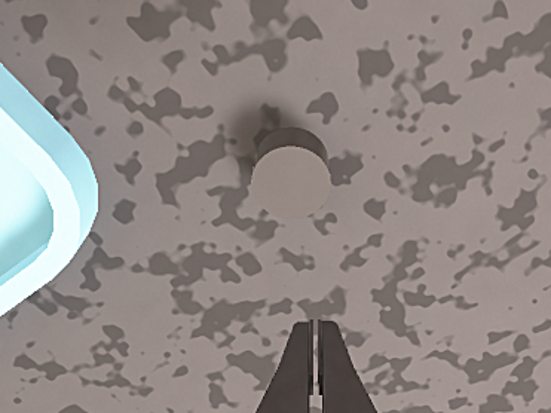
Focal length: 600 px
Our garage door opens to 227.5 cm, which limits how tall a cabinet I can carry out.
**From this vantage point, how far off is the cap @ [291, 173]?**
17.4 cm

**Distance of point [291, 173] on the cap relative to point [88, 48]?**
6.9 cm

